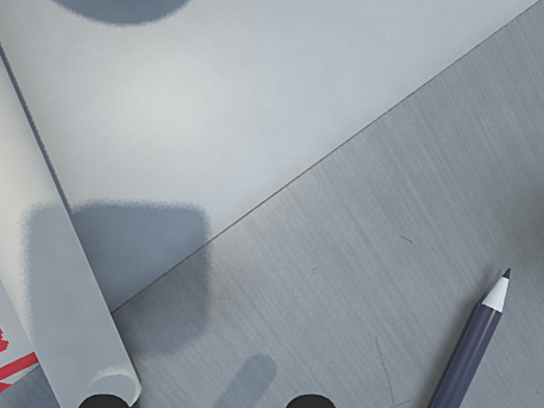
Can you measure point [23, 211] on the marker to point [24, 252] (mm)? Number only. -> 8
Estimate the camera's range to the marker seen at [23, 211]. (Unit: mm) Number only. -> 79
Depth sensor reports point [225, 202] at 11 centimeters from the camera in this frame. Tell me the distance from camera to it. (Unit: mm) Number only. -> 110
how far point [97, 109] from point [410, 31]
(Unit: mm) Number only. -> 93
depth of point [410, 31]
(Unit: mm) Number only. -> 123
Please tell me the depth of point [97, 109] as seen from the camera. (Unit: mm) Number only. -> 100
